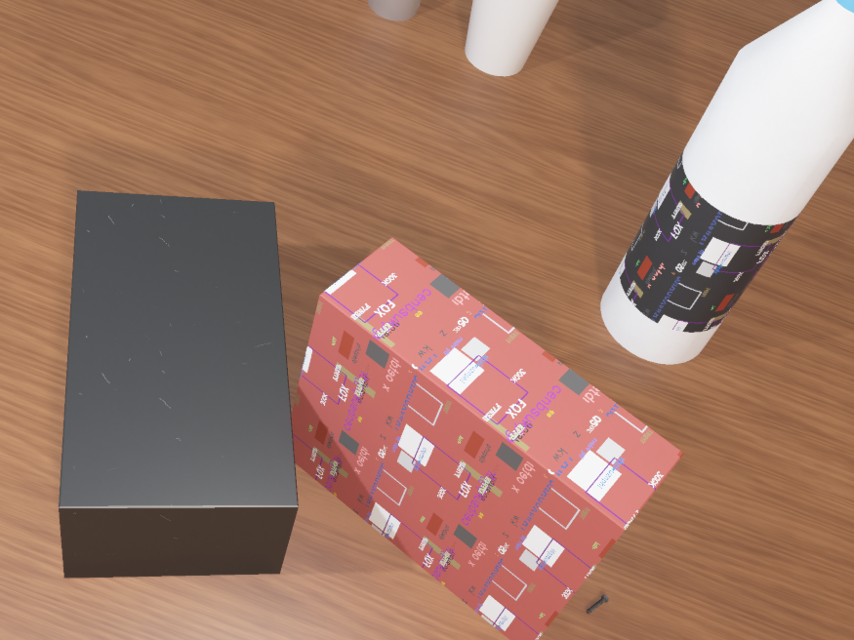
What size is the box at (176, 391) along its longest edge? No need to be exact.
about 24 cm

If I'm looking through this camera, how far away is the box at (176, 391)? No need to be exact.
about 63 cm

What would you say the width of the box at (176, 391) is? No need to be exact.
about 13 cm

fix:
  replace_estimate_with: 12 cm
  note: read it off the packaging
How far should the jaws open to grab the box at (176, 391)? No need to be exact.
12 cm

